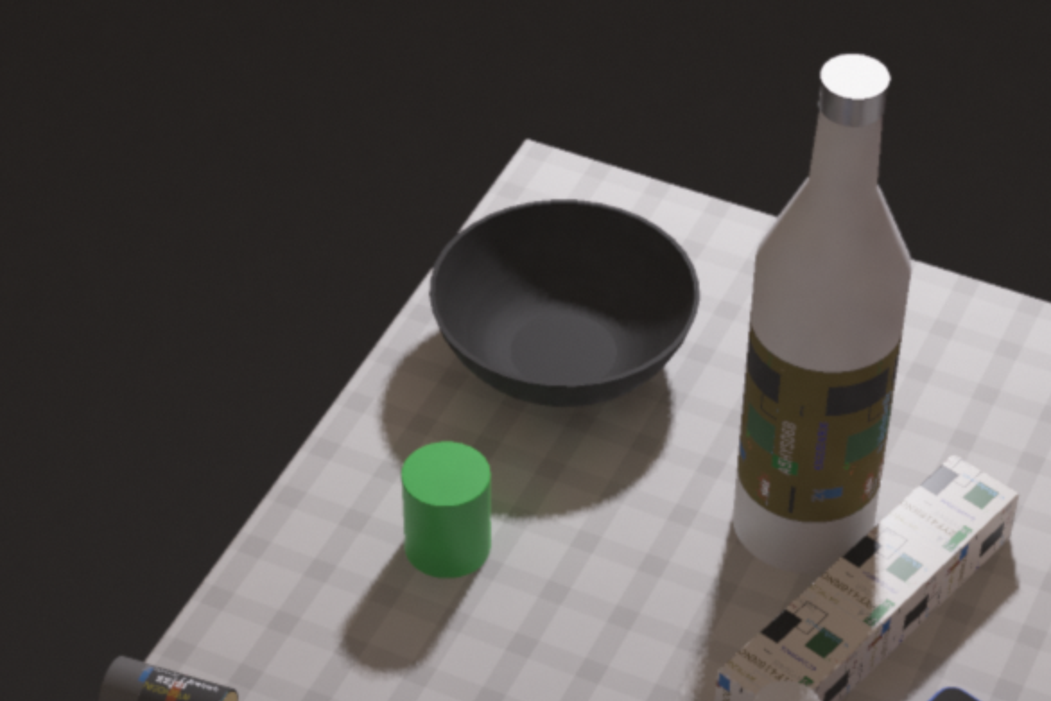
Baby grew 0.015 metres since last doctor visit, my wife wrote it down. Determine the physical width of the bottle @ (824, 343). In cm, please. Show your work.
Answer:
Depth ≈ 129.1 cm
Opposite edges: (753, 304), (902, 323)
Size in the image = √((902 - 753)² + (323 - 304)²) = 150 px
Focal length ≈ 2670 px
Real size = depth × size in the image / focal length = 129.1 × 150 / 2670 = 7.3 cm
